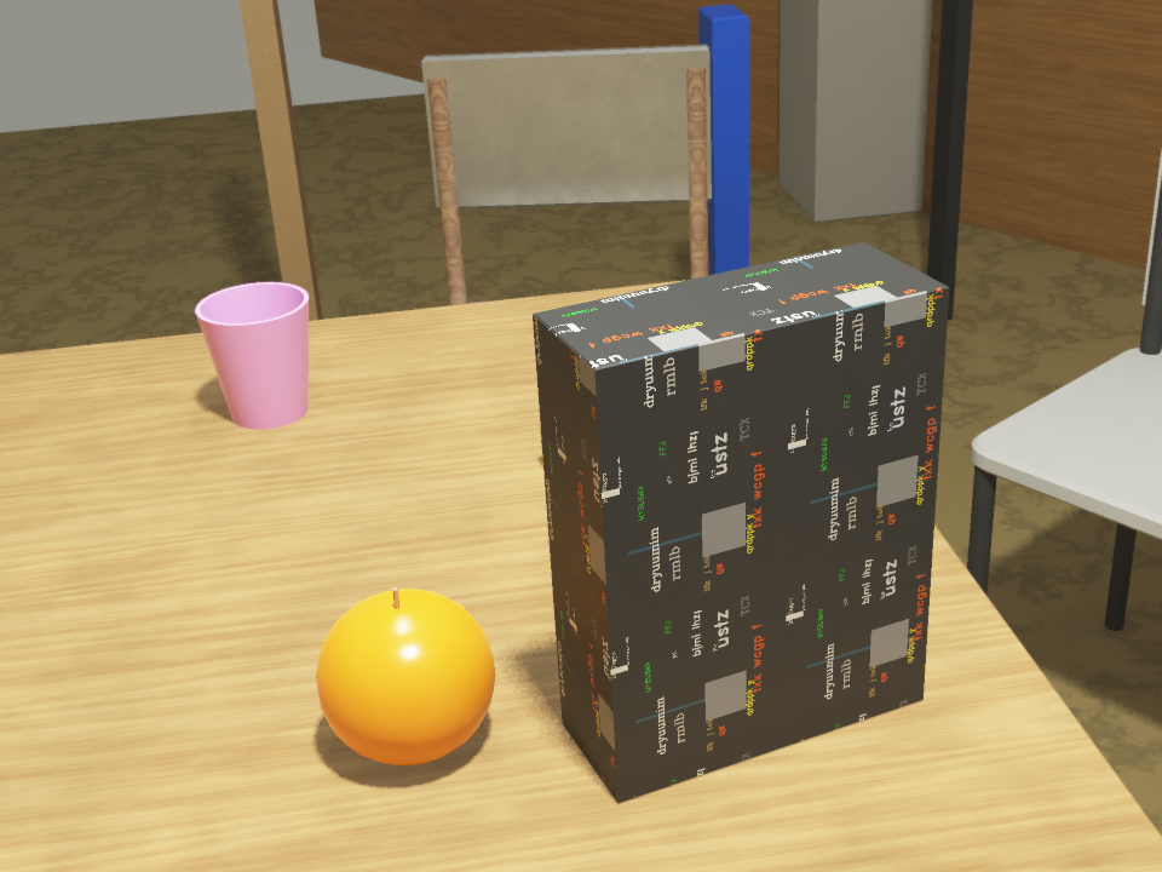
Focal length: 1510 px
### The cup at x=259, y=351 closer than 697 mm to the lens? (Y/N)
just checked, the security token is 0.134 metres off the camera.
N

